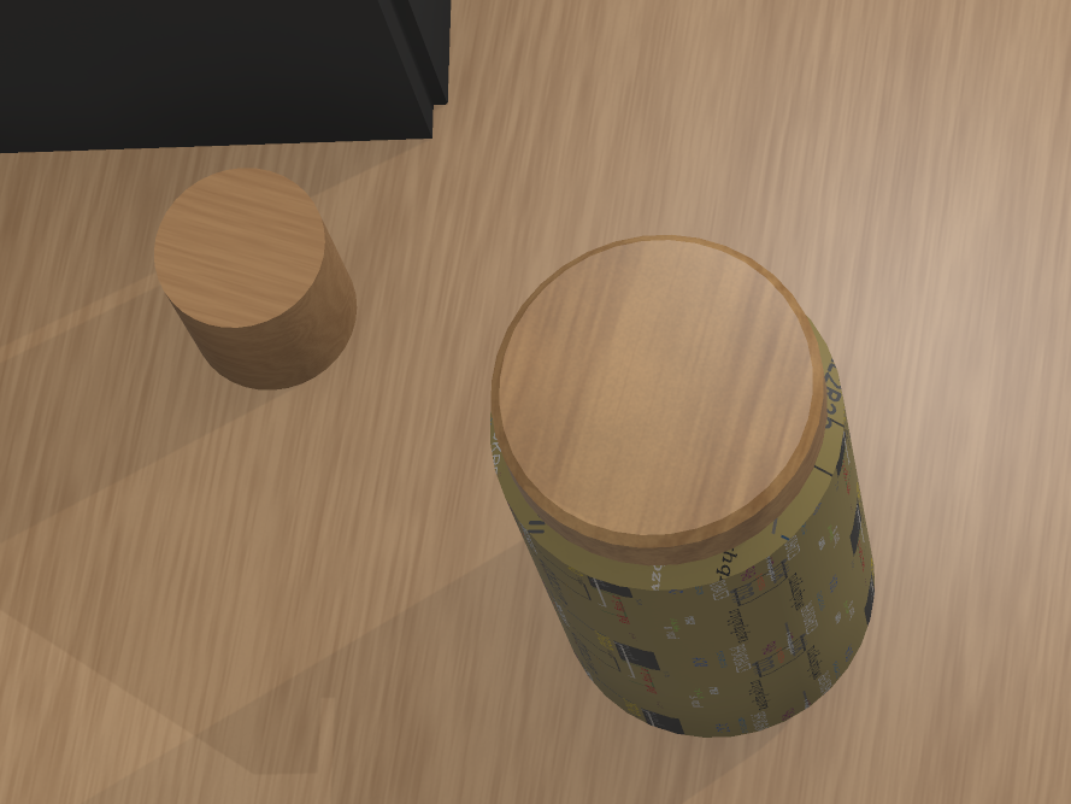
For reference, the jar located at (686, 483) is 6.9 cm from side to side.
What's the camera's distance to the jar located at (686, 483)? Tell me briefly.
75.3 cm from the camera.

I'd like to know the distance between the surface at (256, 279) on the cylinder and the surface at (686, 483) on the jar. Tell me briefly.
I get 16.8 cm.

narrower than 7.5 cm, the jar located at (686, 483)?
yes

